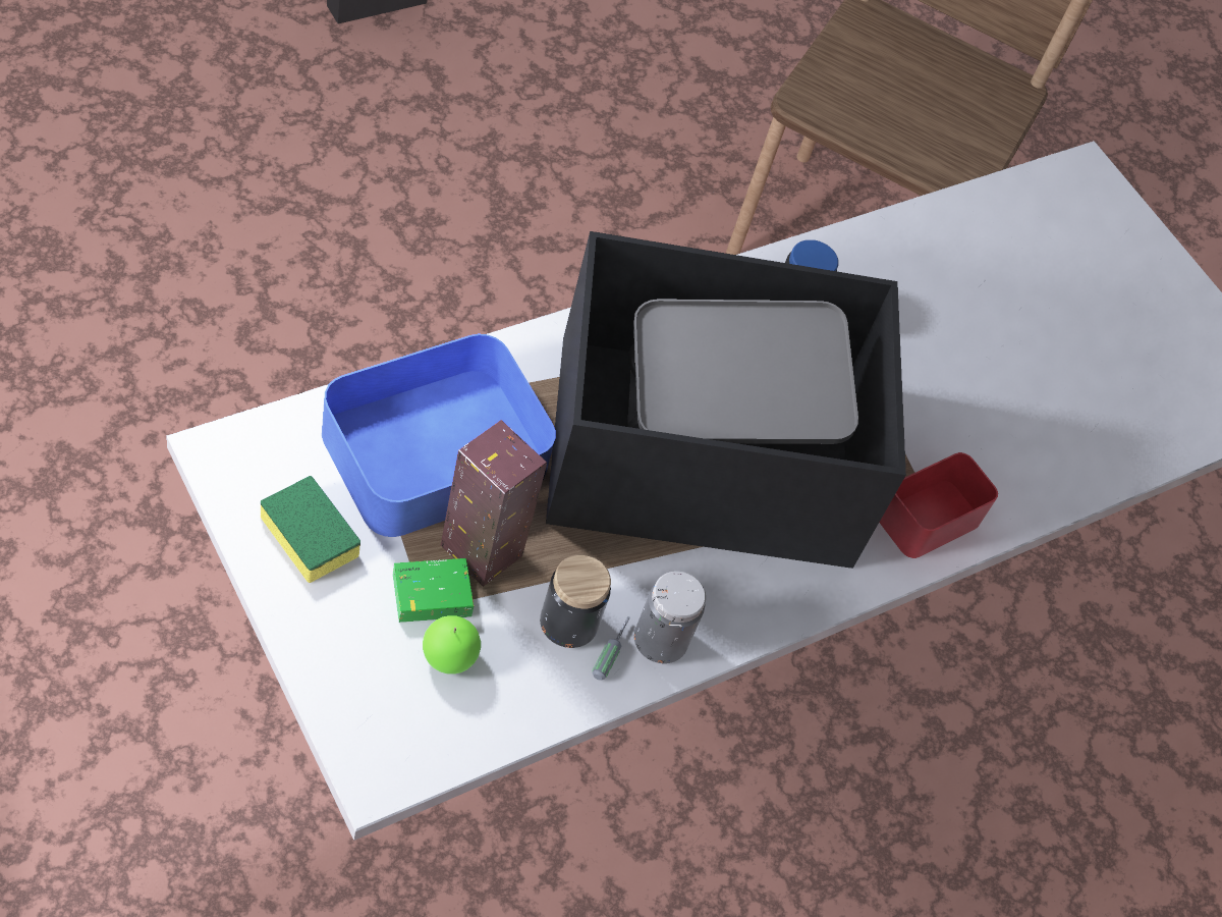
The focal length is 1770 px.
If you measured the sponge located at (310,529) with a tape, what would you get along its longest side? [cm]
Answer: 12 centimeters
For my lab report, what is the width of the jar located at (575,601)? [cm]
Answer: 7 centimeters
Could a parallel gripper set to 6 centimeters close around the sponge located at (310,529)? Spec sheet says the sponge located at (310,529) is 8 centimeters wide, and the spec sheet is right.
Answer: no
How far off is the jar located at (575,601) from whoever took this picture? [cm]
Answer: 207 centimeters
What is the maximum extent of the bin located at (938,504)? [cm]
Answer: 16 centimeters
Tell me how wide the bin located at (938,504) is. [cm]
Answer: 10 centimeters
